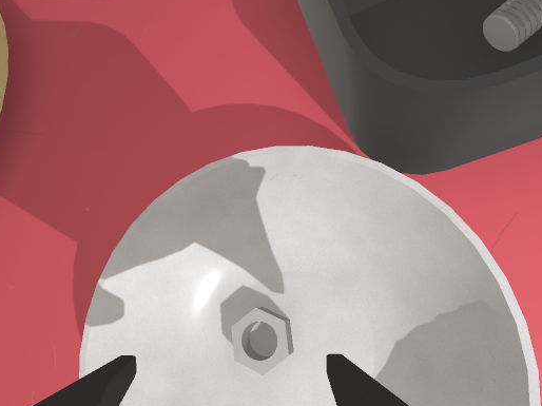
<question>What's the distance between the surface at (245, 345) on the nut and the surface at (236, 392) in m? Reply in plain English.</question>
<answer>It's about 0.025 m.</answer>
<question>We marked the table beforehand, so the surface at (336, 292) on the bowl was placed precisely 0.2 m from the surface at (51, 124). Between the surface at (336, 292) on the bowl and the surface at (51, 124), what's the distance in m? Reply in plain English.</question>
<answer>Straight line: 0.2 m.</answer>
